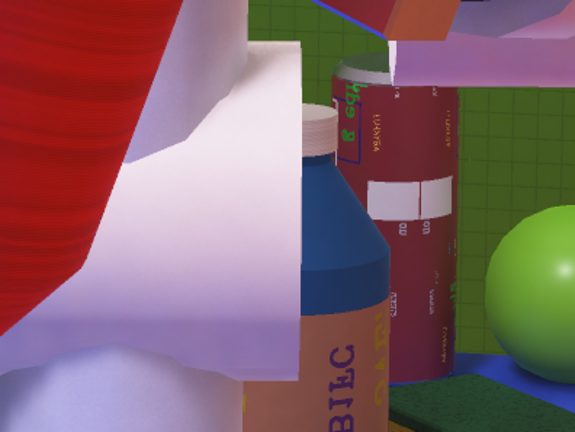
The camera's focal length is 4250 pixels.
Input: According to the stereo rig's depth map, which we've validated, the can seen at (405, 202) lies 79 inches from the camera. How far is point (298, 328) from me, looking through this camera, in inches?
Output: 57.9
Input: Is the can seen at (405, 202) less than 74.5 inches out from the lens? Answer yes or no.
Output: no
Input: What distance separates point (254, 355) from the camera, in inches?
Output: 58.4
